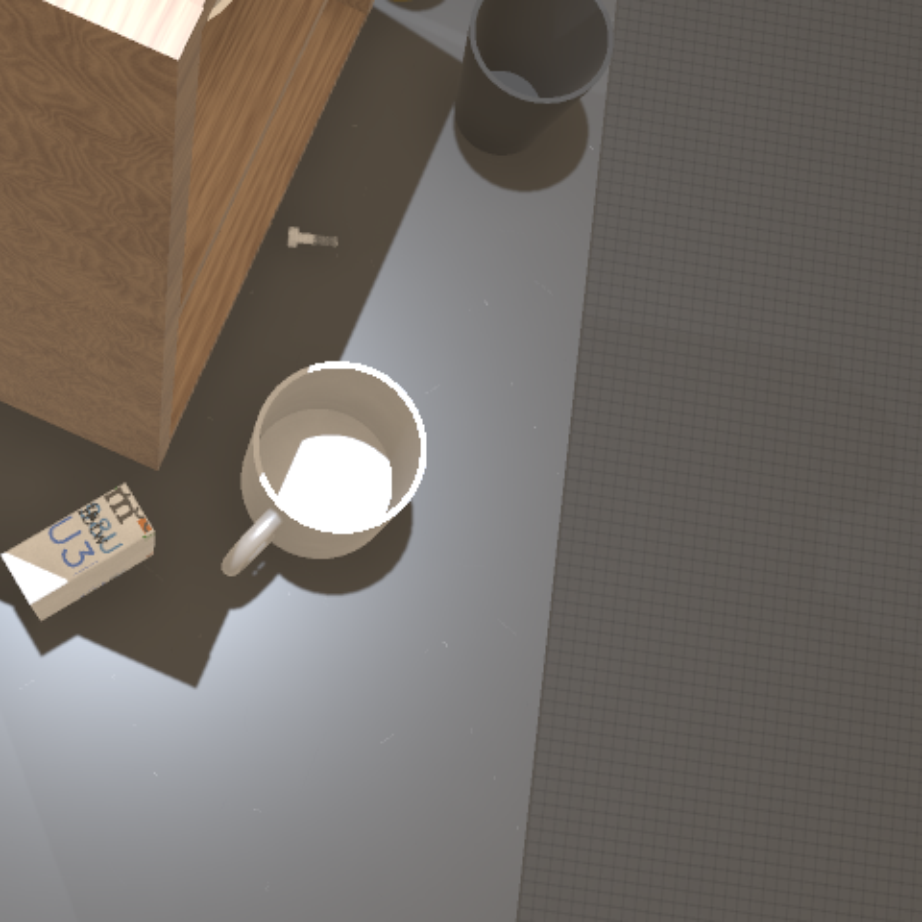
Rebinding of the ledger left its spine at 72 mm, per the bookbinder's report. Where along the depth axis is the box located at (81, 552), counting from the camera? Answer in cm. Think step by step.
Physical size ≈ 7.0 cm
Endpoints: (21, 587), (144, 515)
Size in pixels = √((144 - 21)² + (587 - 515)²) = 143 px
Focal length ≈ 1610 px
Depth = focal length · physical size / size in pixels = 1610 · 7.0 / 143 = 78.8 cm
